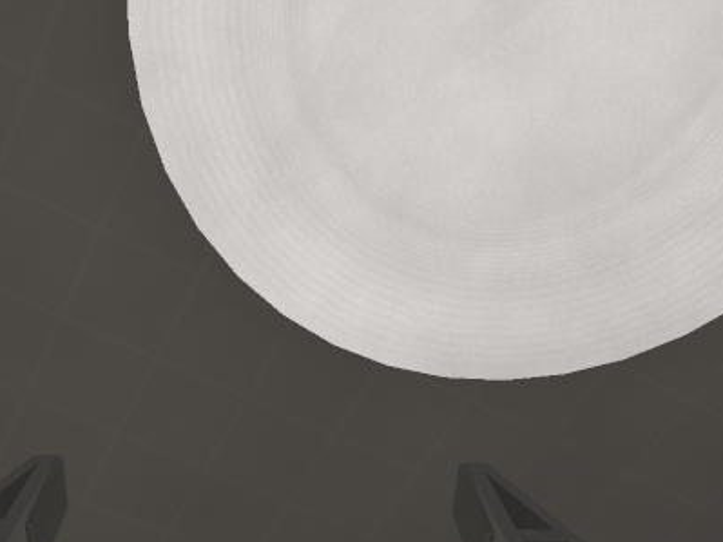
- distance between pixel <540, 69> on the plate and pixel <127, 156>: 9 cm
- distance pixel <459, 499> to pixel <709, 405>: 11 cm
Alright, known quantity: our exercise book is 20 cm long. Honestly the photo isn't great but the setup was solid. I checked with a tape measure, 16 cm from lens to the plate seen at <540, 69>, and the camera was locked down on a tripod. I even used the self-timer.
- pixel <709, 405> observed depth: 21 cm
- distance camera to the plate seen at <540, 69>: 16 cm
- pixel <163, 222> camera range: 16 cm
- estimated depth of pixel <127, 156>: 16 cm
